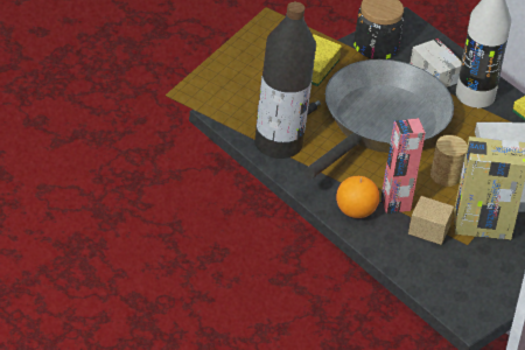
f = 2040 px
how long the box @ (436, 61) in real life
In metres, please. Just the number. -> 0.1
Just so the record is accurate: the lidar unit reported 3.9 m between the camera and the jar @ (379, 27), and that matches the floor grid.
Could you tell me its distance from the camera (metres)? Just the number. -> 3.9
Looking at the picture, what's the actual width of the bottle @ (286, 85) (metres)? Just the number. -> 0.08
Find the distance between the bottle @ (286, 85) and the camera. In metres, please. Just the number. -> 3.59
